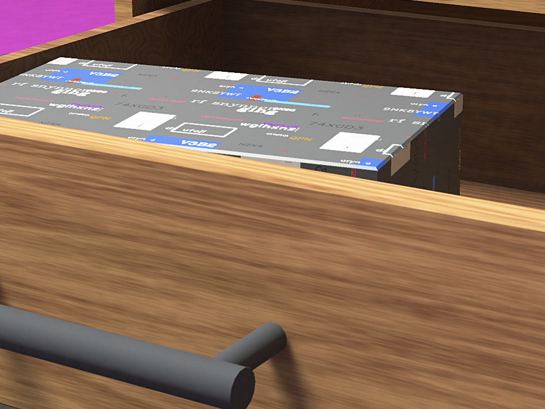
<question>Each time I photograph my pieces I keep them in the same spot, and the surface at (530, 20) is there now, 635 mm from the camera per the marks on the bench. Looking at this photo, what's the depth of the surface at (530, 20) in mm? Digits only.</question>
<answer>635</answer>
